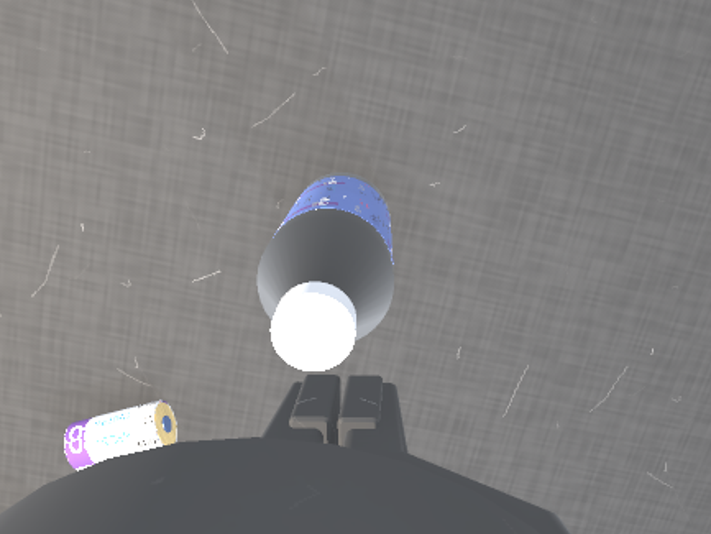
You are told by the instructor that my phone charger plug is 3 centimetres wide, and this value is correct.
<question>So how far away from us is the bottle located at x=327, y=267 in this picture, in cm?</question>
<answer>approx. 25.3 cm</answer>
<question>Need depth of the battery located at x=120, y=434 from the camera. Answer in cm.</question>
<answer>approx. 42.3 cm</answer>
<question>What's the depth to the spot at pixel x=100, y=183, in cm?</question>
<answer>approx. 40.9 cm</answer>
